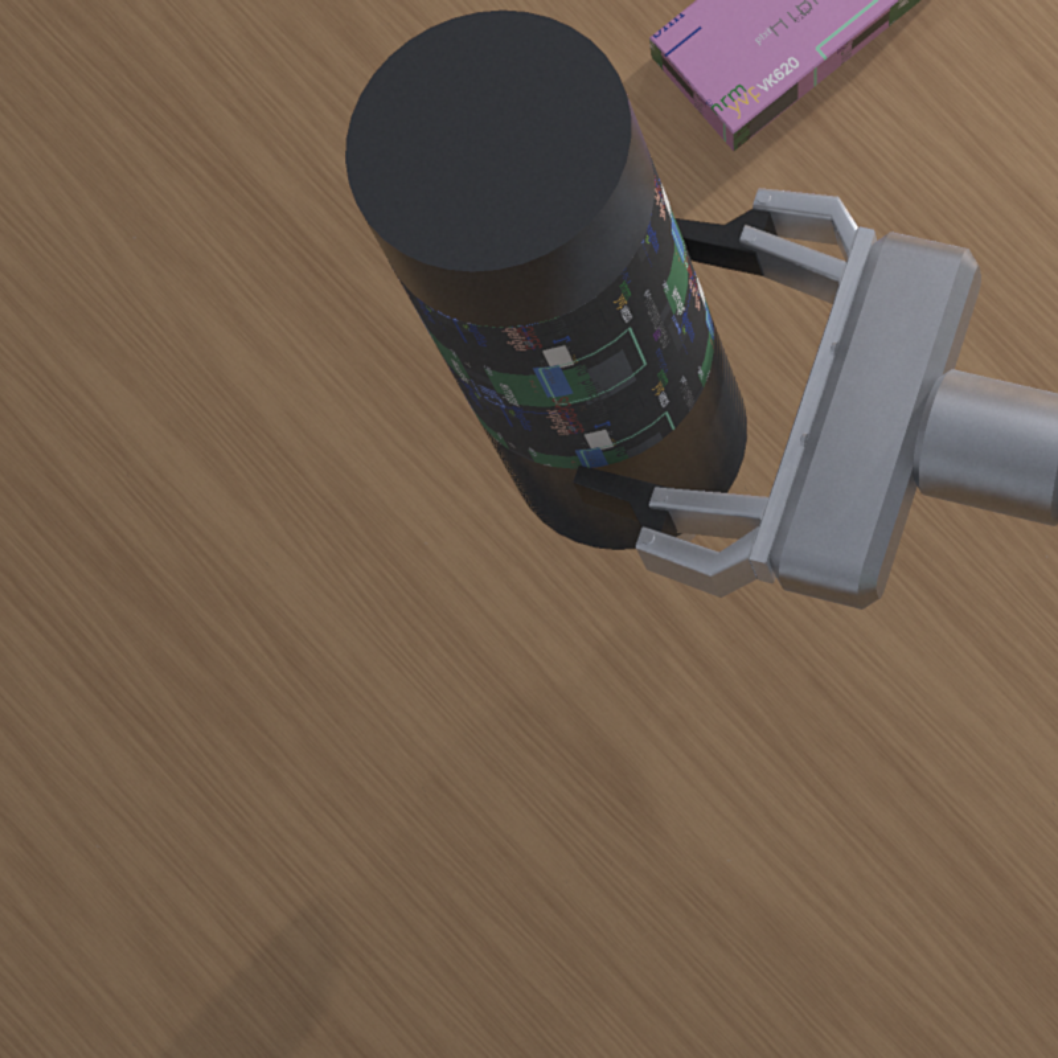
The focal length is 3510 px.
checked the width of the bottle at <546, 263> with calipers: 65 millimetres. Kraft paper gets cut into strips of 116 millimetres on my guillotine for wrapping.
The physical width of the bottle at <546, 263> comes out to 65 millimetres.
